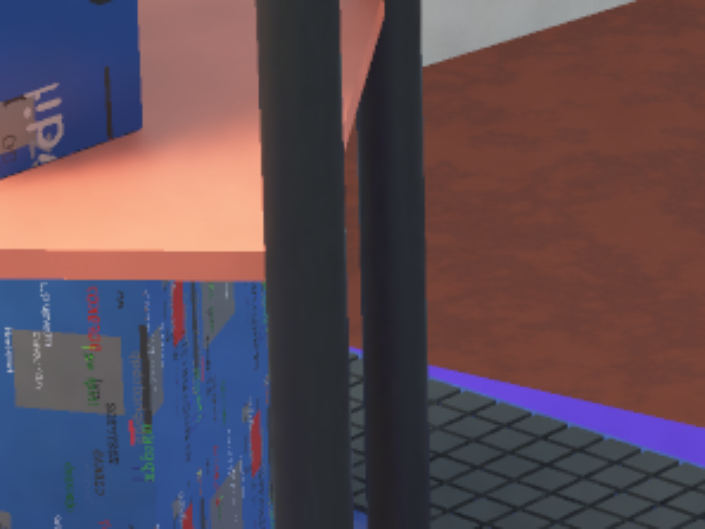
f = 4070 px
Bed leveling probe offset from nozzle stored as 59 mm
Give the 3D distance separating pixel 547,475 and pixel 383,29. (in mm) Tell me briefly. Just about 469 mm.
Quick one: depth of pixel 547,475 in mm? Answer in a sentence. It's roughly 1575 mm from the lens.
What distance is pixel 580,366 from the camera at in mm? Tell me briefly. Somewhere near 4049 mm.
